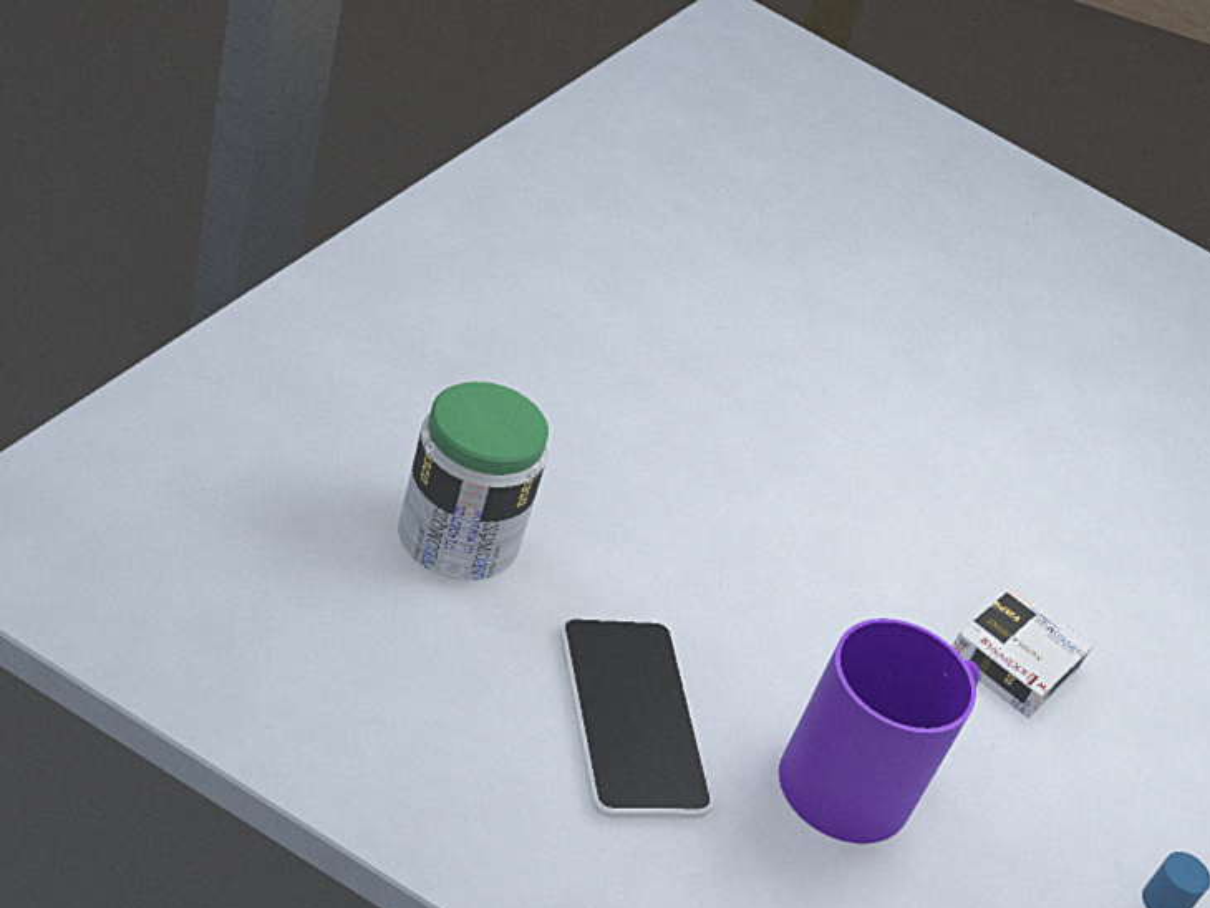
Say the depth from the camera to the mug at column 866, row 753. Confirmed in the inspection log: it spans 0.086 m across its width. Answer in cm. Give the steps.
Real span ≈ 8.6 cm (your figure)
Opposite edges: (811, 699), (940, 764)
Apparent span = sqrt((940 - 811)^2 + (764 - 699)^2) = 144 px
Focal length ≈ 1860 px
Depth = focal length * real span / apparent span = 1860 * 8.6 / 144 = 111.1 cm
